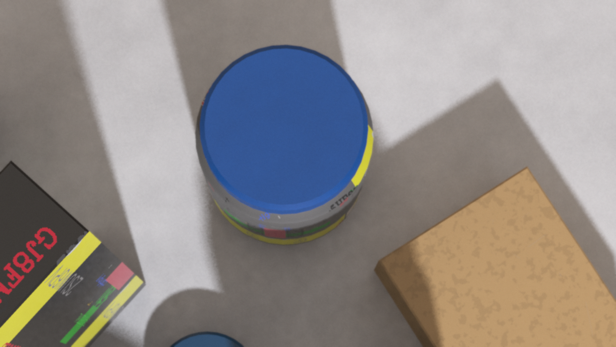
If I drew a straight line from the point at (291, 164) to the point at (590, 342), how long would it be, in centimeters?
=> 15.2 cm
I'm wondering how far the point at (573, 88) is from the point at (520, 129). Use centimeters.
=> 3.1 cm
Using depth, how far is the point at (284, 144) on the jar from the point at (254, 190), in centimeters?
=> 2.1 cm
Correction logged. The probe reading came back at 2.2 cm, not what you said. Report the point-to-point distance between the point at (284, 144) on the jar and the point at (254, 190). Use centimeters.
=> 2.2 cm
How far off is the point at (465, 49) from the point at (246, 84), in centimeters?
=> 15.2 cm
